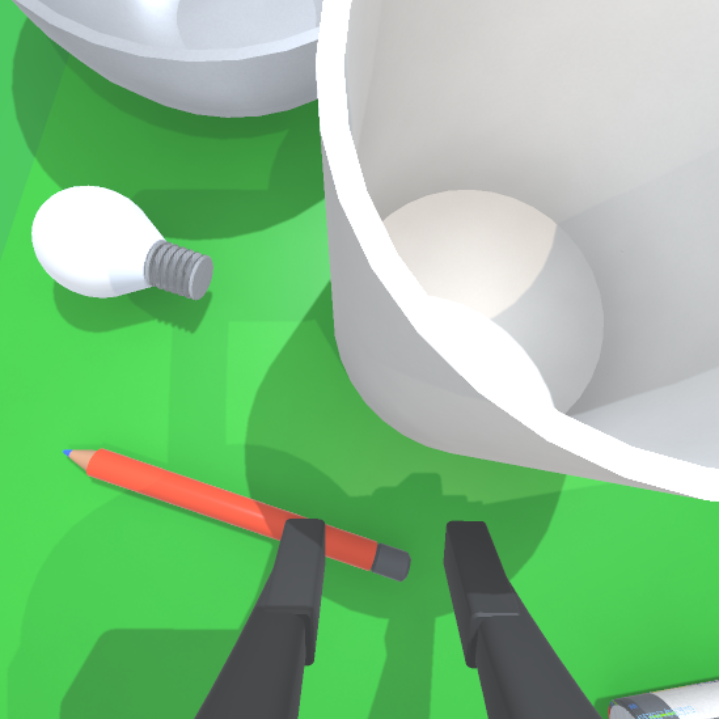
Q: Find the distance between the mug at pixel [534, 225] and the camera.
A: Looks like 0.15 m.
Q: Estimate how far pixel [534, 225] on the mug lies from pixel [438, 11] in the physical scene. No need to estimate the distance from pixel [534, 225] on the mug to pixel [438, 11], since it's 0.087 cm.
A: Roughly 0.087 m. The 0.087 cm figure must have the wrong number or unit.
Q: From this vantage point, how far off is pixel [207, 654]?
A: Pixel [207, 654] sits about 0.128 m away.
